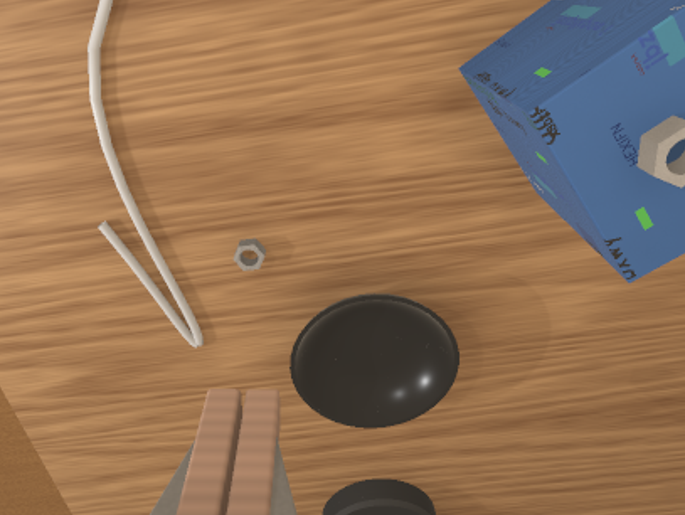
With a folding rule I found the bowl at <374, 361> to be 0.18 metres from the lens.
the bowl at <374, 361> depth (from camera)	0.18 metres
